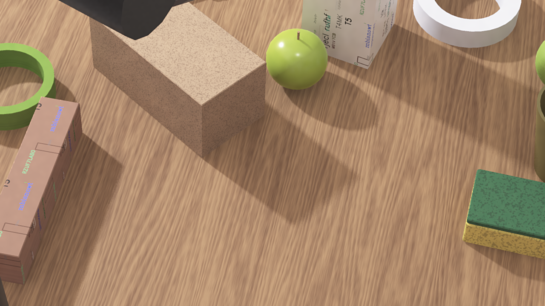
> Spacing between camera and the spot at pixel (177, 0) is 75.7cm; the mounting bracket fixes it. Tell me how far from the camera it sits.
75.7cm
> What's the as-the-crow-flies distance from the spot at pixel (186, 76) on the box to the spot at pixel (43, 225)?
around 15.4cm
